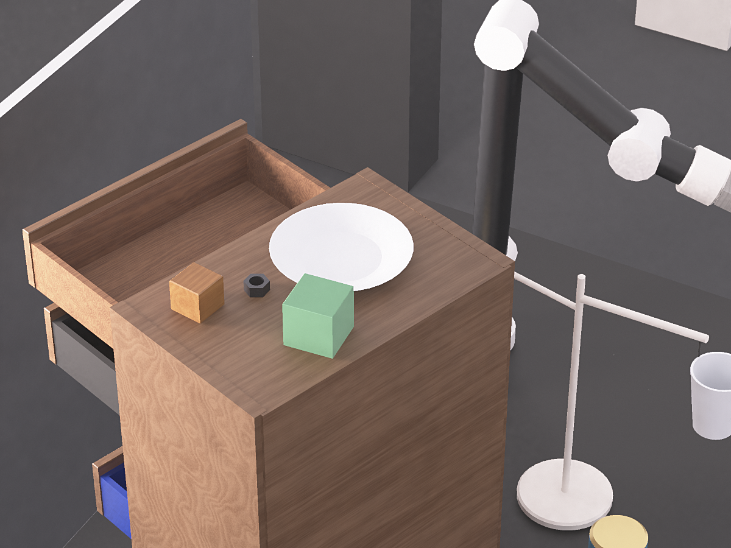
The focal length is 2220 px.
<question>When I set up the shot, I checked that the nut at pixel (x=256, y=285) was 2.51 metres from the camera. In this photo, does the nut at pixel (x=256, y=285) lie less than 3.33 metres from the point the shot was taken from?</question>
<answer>Yes.</answer>
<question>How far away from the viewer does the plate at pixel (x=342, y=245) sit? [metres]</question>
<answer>2.56</answer>
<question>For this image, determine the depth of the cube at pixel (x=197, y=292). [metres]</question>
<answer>2.43</answer>
